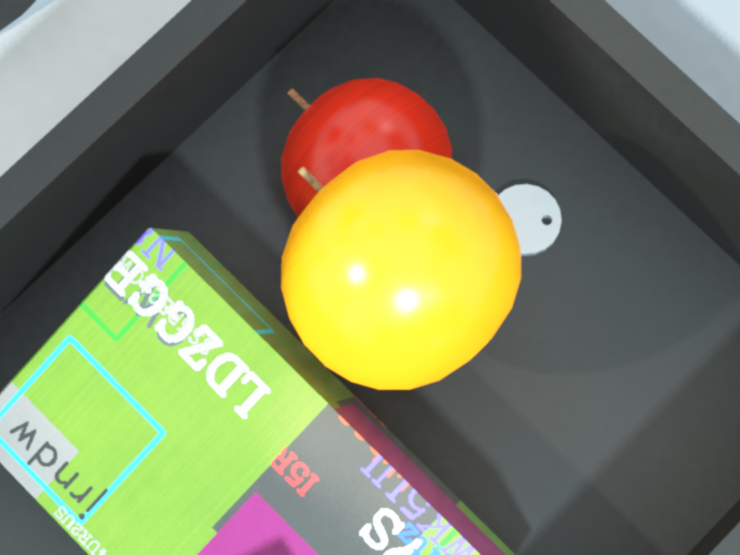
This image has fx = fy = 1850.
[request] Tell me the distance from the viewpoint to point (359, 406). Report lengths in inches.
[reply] 24.7 in.
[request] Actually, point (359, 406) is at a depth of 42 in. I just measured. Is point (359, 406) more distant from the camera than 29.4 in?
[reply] Yes.
